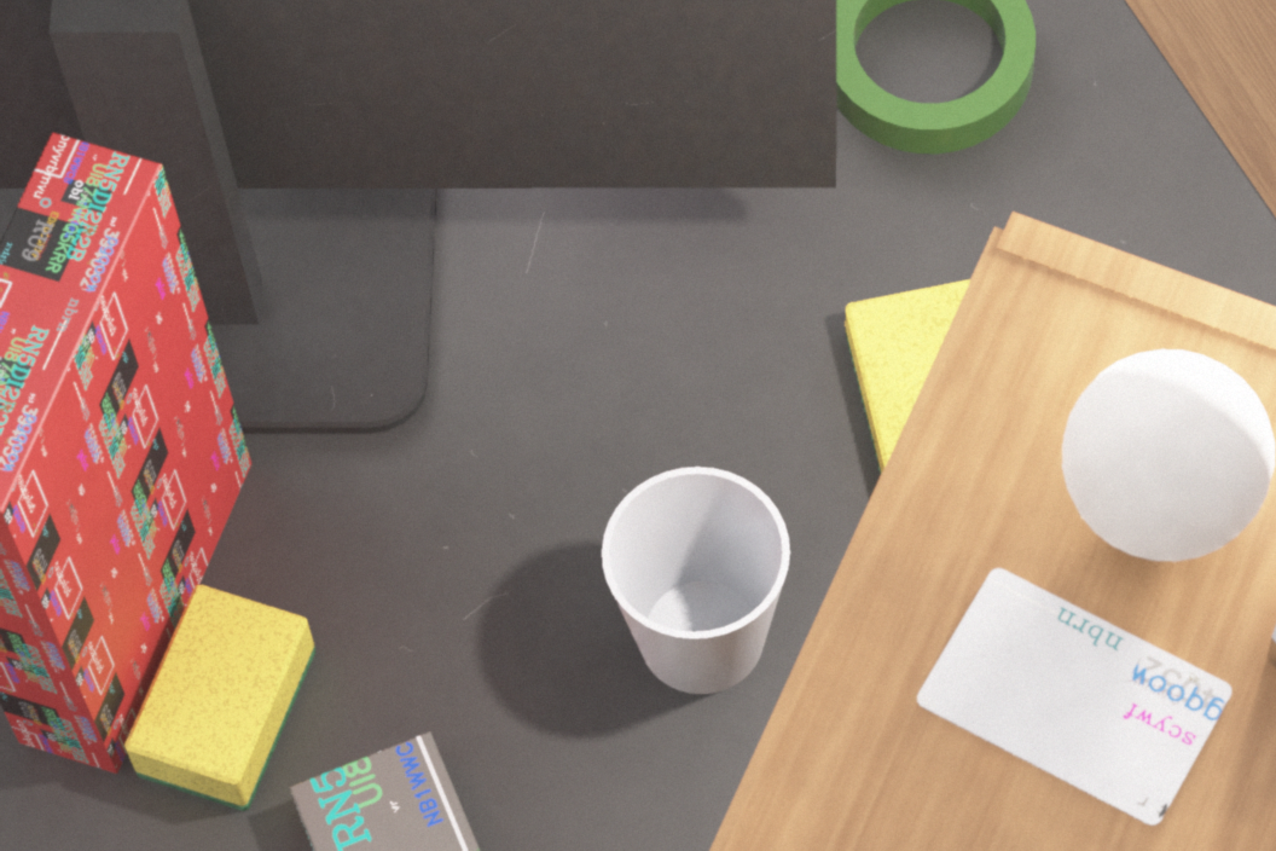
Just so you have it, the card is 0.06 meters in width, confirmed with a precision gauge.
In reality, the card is 0.06 meters wide.
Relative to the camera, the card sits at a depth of 1.44 meters.
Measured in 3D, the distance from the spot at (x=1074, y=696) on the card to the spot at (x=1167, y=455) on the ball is 0.1 meters.
